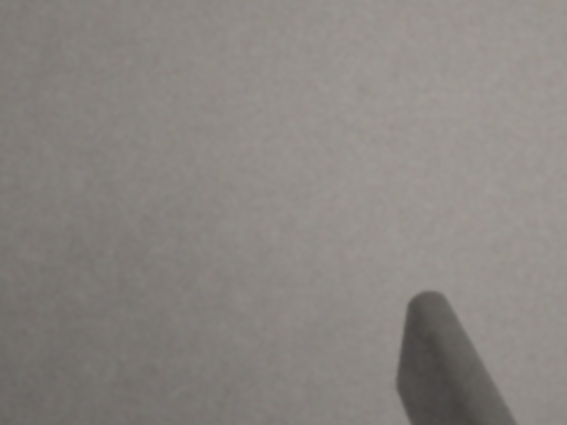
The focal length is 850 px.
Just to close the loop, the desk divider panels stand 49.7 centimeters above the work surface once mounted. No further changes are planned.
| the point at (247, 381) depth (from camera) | 23.7 centimeters |
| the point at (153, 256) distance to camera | 23.5 centimeters |
